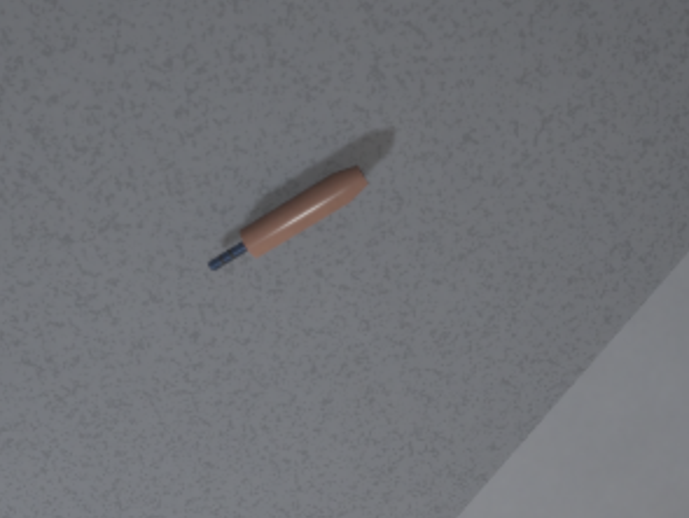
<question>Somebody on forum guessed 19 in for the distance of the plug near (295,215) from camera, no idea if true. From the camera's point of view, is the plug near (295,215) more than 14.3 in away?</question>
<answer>No</answer>
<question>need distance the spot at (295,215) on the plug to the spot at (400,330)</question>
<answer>2.4 in</answer>
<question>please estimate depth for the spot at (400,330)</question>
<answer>9.9 in</answer>
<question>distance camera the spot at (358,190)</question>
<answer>8.6 in</answer>
